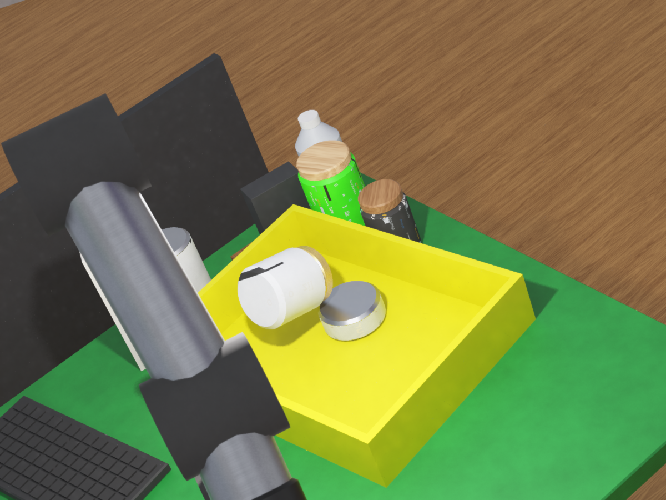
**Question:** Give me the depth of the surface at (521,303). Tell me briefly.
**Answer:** Somewhere near 1.67 metres.

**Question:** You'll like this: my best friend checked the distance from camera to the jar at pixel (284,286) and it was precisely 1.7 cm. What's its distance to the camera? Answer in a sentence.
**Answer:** That 1.7 cm doesn't fit this picture. I'd estimate 1.7 metres.

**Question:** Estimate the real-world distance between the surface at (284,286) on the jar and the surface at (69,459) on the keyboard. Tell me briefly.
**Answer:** approx 0.35 metres

